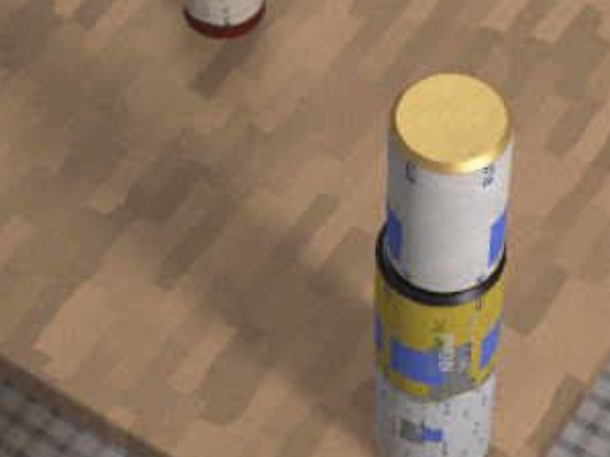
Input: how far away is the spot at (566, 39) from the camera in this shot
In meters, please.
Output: About 1.74 m
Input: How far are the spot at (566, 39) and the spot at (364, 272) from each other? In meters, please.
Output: About 0.25 m
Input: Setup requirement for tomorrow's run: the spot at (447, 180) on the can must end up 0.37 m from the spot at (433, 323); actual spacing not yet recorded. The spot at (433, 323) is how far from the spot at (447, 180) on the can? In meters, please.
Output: About 0.13 m
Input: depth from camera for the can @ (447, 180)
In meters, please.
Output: About 1.26 m
